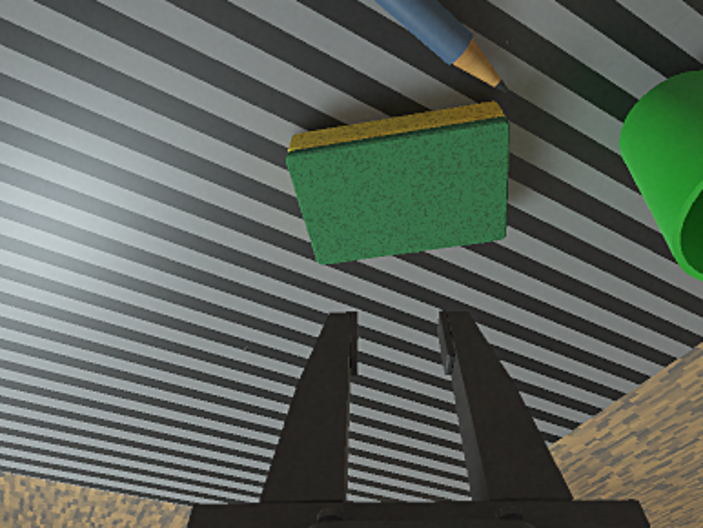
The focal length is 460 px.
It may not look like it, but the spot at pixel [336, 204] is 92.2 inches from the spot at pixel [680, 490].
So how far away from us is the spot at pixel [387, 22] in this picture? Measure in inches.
Roughly 8 inches

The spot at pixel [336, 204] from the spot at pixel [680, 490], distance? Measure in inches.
92.2 inches

